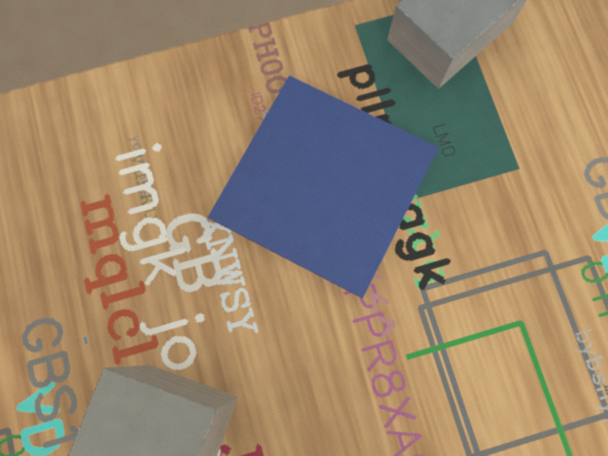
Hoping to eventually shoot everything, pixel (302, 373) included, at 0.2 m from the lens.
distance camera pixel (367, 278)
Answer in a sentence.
Seen from the camera, pixel (367, 278) lies at a depth of 0.259 m.
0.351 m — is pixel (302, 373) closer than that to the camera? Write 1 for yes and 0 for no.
1
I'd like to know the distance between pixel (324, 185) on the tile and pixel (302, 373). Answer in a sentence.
From pixel (324, 185) on the tile to pixel (302, 373) it is 0.084 m.
